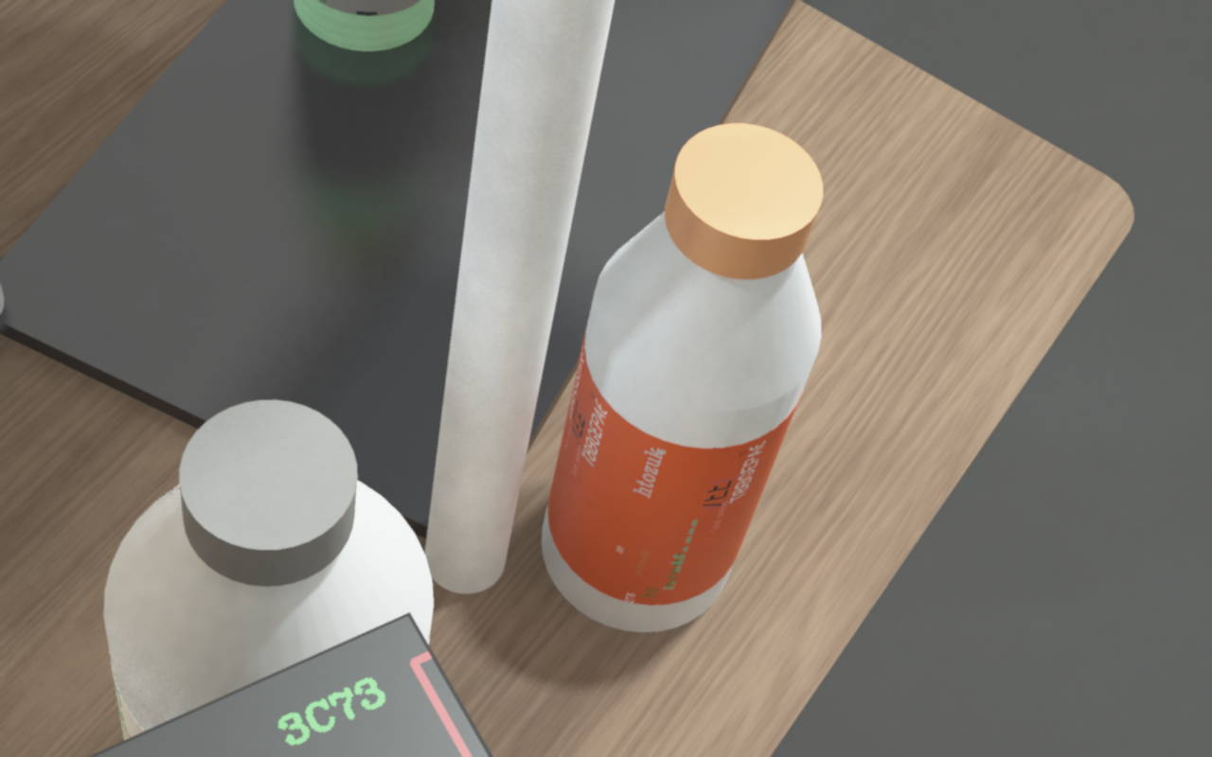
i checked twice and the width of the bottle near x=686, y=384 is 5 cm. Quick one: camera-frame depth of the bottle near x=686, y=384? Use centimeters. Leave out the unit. 40.8
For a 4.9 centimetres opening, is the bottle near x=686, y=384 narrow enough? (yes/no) No
